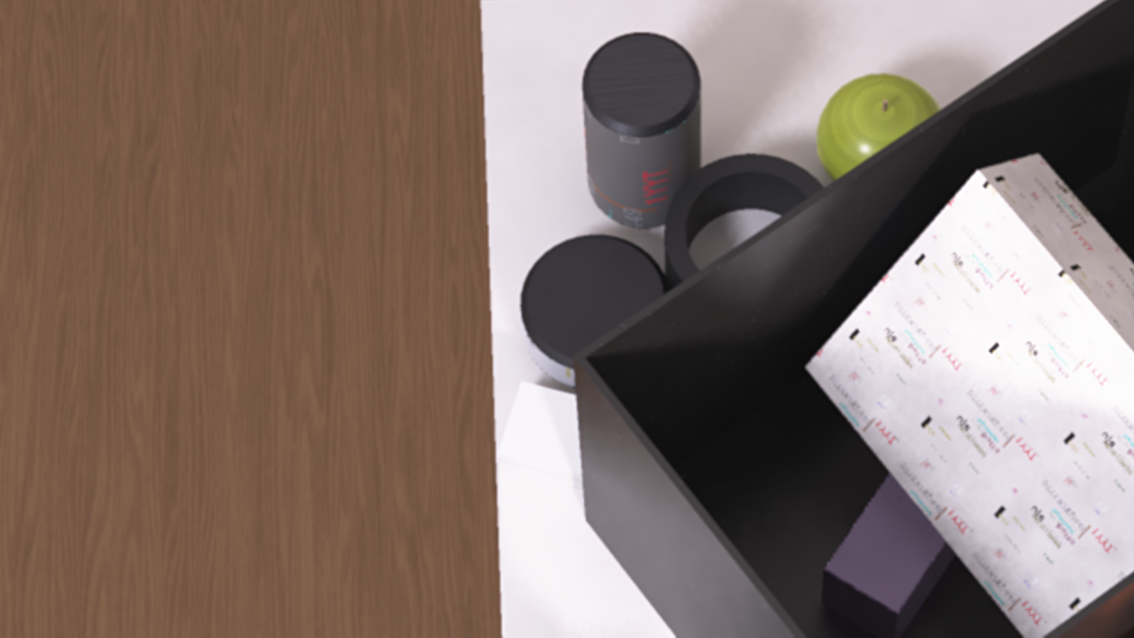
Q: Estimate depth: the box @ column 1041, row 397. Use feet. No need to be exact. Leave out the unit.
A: 6
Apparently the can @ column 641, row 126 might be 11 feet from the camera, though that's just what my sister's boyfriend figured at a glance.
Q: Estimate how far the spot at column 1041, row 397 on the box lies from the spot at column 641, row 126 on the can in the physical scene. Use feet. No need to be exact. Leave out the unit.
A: 1
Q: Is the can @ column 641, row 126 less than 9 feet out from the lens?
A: yes
